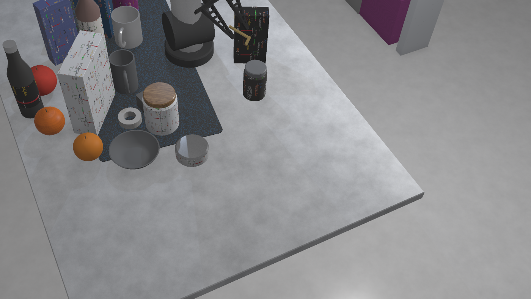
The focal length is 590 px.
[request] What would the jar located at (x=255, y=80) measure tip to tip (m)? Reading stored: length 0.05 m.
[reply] 0.05m.
